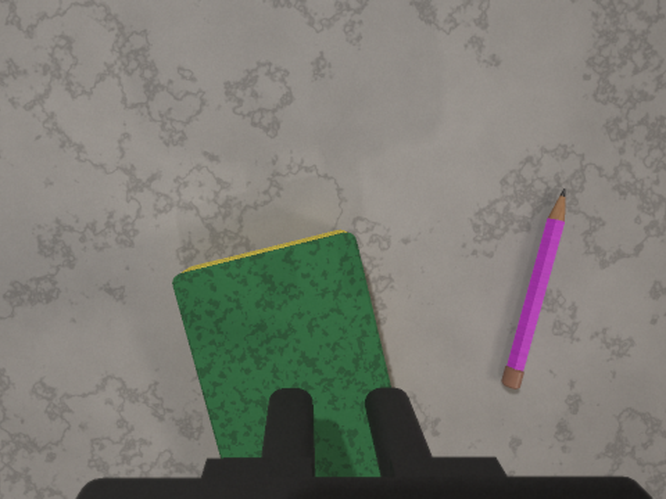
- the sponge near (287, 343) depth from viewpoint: 17.6cm.
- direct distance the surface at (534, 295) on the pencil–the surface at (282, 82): 14cm.
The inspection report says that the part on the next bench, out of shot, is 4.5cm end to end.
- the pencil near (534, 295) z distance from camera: 20.5cm.
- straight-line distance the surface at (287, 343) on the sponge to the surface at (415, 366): 6.5cm.
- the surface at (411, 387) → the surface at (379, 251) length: 6.3cm.
